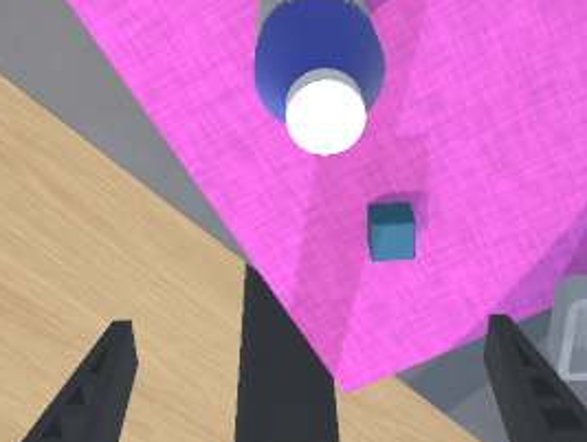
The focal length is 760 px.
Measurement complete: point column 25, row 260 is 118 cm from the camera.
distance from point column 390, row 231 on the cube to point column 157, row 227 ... 84.7 cm.
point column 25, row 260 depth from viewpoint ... 118 cm.
